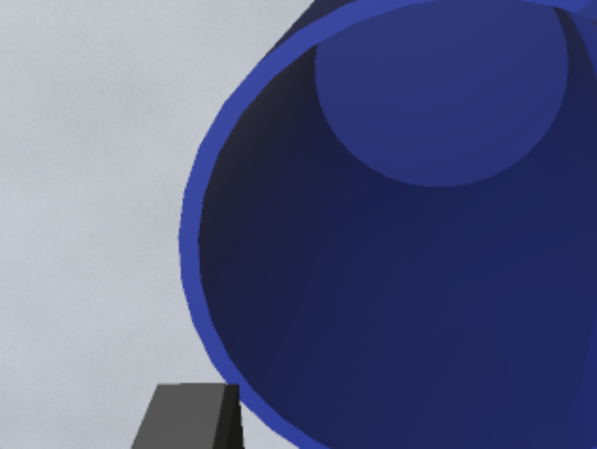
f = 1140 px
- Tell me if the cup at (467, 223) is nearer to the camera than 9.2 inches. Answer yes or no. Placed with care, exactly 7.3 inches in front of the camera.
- Yes.
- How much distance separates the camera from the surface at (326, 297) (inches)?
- It's 6.4 inches away.
